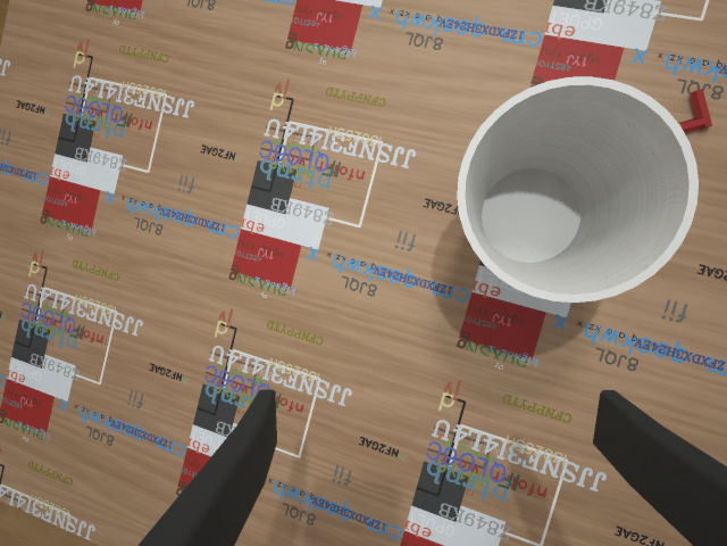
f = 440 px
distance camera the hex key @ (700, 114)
0.227 m
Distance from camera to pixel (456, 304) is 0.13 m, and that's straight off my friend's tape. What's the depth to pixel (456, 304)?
0.13 m
